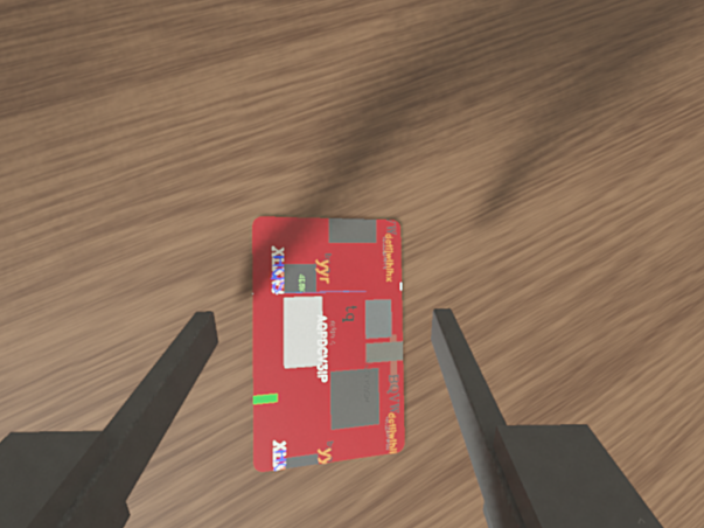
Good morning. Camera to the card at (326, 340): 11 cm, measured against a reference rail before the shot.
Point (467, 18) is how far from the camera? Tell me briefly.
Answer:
12.6 cm.
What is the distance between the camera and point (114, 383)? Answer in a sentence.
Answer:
The camera is 9.7 cm from point (114, 383).
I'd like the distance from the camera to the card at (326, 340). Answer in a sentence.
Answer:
You said it's 11 cm.
